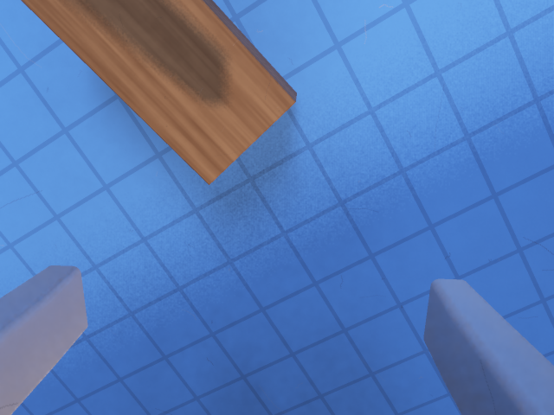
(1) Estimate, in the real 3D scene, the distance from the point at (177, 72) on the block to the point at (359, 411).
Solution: The distance is about 9.9 inches.
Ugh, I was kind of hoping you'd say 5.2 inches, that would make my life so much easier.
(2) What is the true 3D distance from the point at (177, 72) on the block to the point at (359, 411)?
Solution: Close to 9.9 inches.
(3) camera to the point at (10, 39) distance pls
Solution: Around 9.3 inches.
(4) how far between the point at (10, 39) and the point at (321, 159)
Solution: About 7.1 inches, straight-line.
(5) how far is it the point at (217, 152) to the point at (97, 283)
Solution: They're about 5.7 inches apart.
